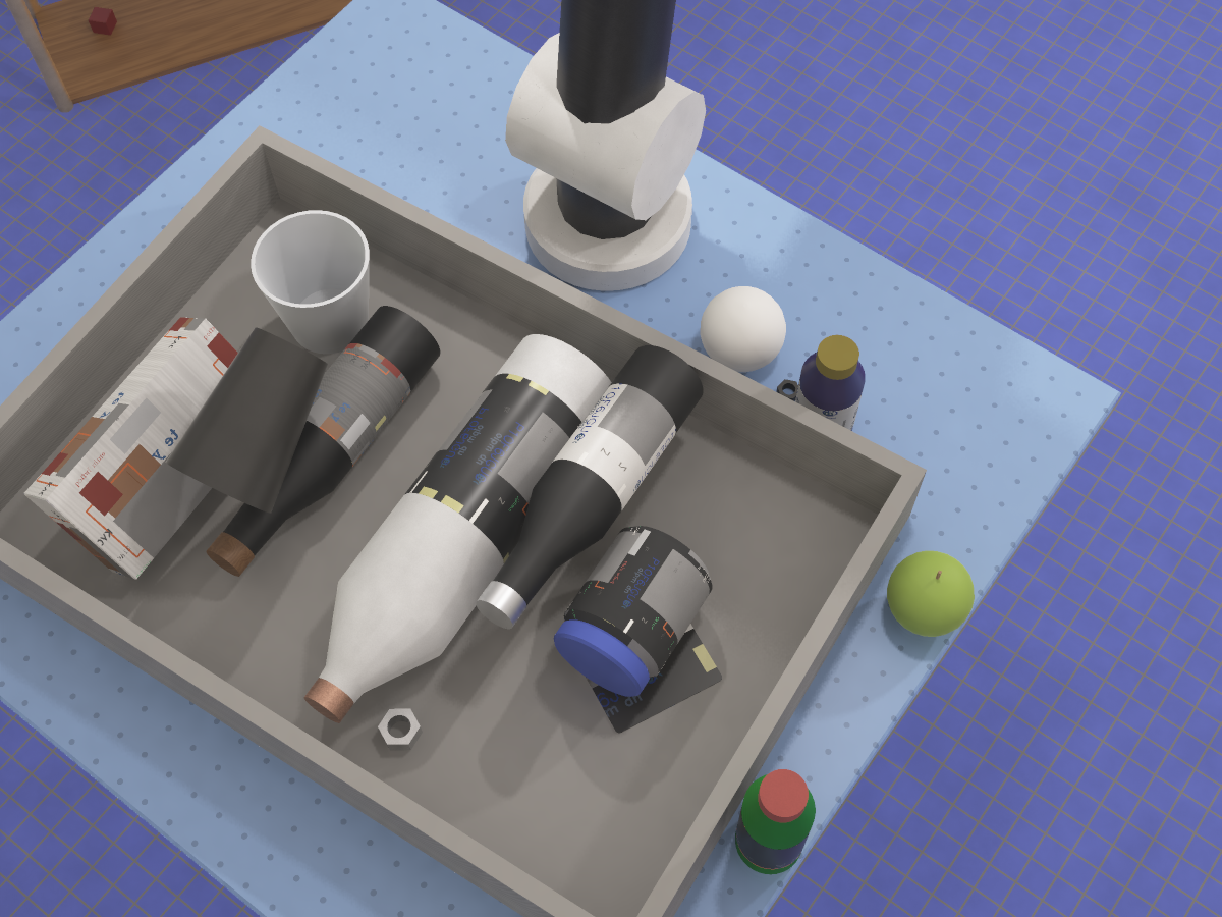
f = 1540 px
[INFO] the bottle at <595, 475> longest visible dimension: 23.6cm
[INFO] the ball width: 6.4cm
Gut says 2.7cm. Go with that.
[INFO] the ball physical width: 6.4cm
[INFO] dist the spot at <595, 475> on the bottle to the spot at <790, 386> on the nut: 22.3cm
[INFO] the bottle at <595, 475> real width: 5.9cm
